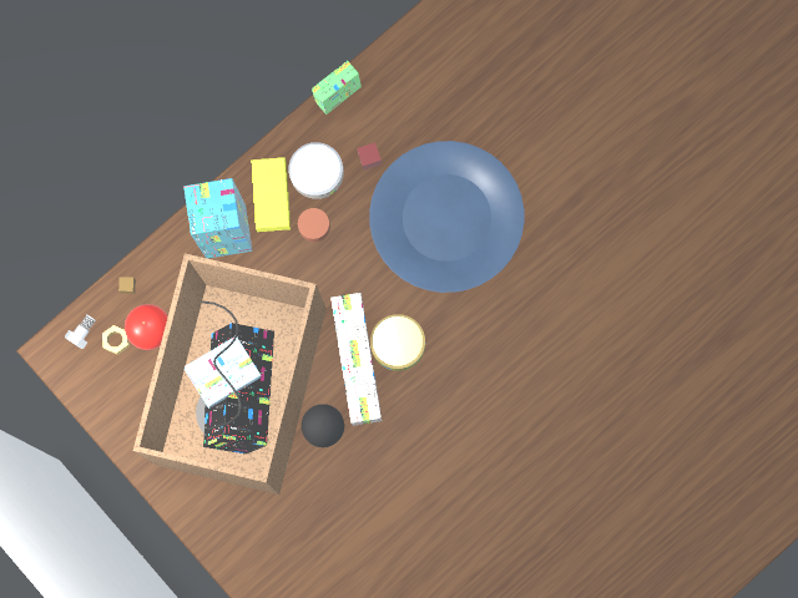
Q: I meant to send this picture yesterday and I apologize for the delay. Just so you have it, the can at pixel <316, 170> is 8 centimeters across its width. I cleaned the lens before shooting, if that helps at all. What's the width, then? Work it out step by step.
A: Actual size ≈ 8.0 cm, as given
No estimate is needed, so the answer is 8.0 cm.
